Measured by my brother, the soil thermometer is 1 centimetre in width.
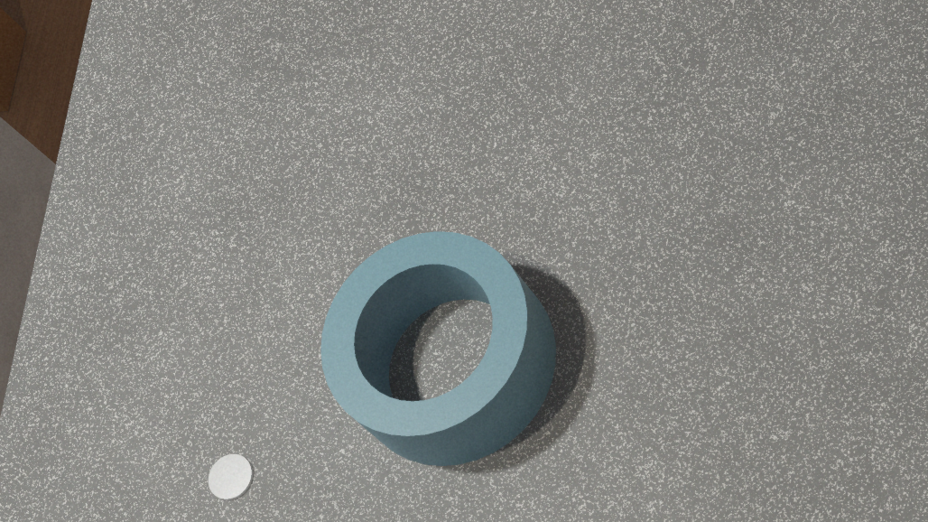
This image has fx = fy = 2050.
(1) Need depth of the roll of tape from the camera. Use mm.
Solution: 1095 mm.
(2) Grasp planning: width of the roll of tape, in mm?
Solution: 110 mm.
